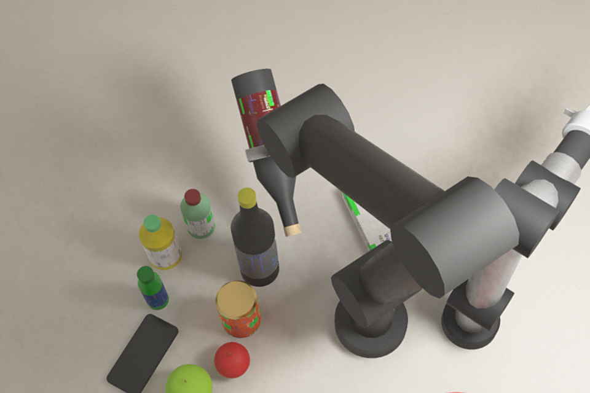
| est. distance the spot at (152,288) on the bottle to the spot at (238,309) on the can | 16.6 cm |
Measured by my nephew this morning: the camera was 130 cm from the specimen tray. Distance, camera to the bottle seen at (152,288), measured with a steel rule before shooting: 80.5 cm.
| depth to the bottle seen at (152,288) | 80.5 cm |
